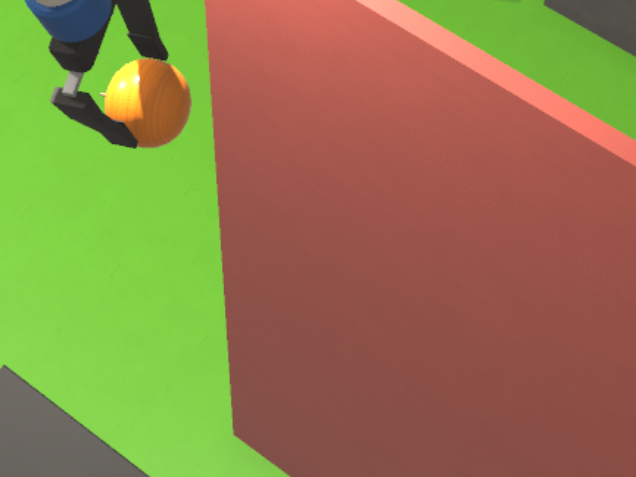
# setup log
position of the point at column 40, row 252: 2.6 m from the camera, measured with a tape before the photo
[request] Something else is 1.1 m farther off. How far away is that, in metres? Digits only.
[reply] 3.7
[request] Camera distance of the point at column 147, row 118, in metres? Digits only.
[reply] 1.24
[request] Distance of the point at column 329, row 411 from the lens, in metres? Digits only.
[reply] 2.08
